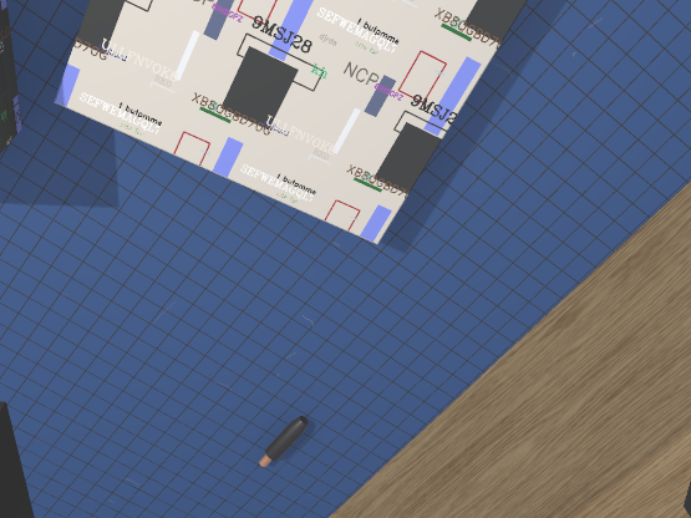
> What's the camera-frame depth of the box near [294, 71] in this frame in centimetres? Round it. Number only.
36
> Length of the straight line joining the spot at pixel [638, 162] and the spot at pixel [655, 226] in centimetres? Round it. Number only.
118
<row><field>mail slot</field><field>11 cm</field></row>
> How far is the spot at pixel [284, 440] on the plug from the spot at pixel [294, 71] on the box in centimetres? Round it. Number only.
24
